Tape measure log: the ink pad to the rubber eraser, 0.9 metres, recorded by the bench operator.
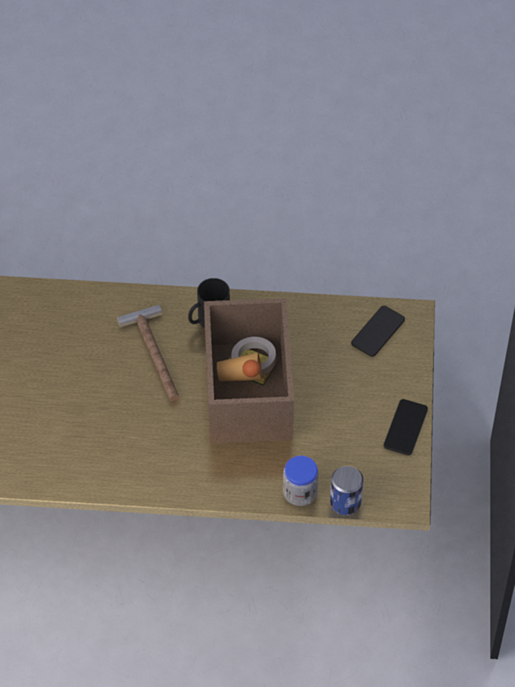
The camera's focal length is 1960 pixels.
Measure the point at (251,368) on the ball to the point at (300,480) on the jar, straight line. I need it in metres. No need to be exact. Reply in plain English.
As the crow flies, the point at (251,368) on the ball to the point at (300,480) on the jar is 0.3 metres.
